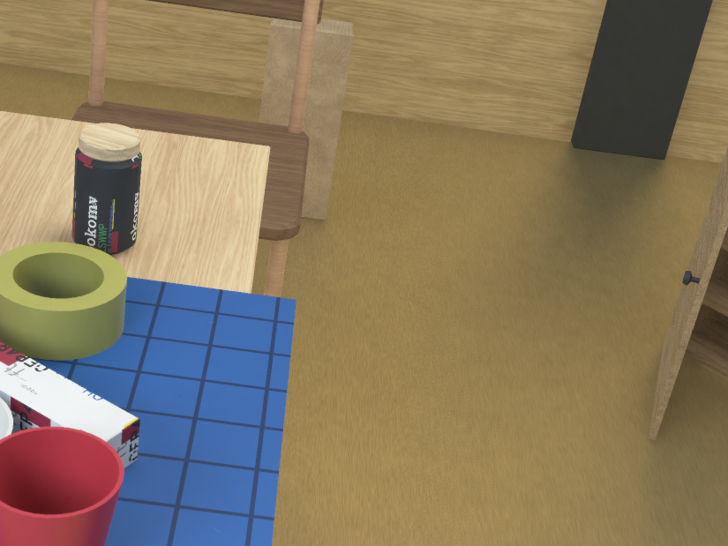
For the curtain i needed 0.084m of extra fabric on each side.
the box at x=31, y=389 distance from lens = 0.92m.
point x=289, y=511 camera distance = 2.14m.
